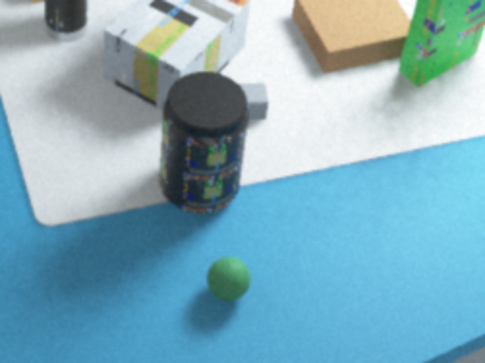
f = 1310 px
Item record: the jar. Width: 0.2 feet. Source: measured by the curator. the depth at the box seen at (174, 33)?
The depth is 3.5 feet.
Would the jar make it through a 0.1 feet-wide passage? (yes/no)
No
